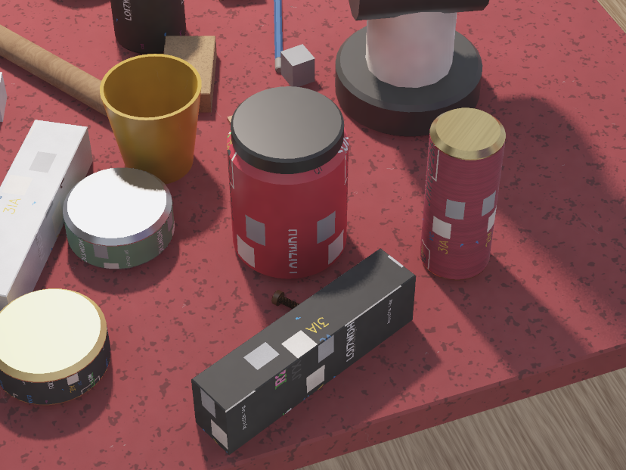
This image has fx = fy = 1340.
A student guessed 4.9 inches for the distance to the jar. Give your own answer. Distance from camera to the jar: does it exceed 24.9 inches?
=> yep
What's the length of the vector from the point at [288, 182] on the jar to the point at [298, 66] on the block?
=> 9.6 inches
